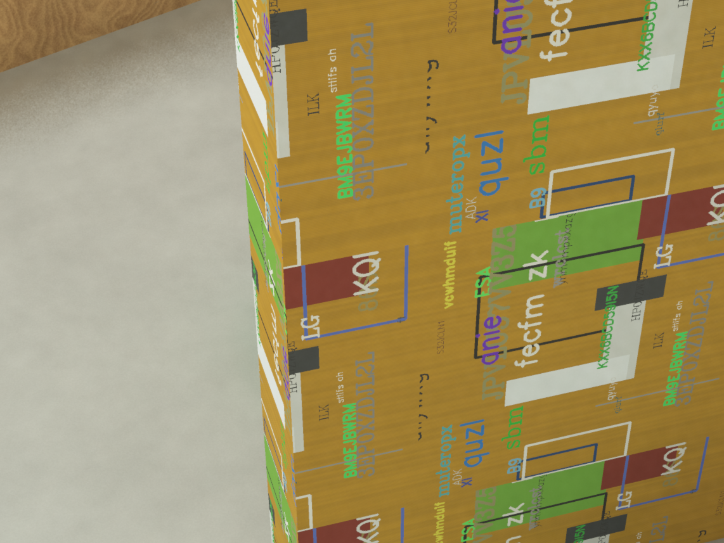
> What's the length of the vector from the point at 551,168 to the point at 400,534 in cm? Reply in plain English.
Going straight from the point at 551,168 to the point at 400,534 covers 17.8 cm.
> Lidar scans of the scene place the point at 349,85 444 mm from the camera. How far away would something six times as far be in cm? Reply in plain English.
Going by the figure you gave, it's 266.4 cm.
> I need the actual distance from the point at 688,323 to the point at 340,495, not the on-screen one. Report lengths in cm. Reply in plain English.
As the crow flies, the point at 688,323 to the point at 340,495 is 14.9 cm.
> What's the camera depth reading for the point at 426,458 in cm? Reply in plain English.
The range from the camera to the point at 426,458 is 56.2 cm.
